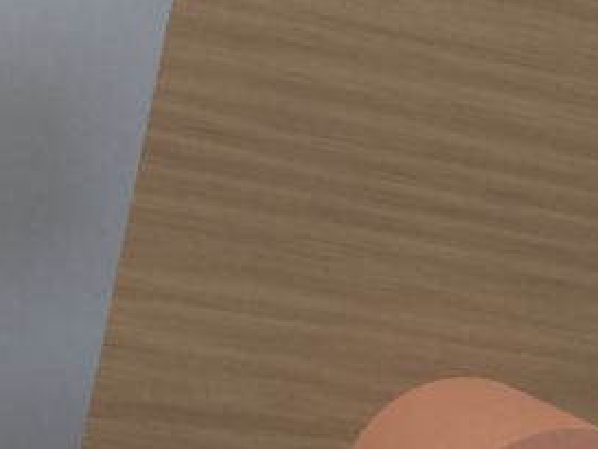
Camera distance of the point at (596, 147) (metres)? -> 0.115 m
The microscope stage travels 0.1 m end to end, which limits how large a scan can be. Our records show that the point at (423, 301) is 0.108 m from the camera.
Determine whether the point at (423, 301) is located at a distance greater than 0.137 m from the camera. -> no
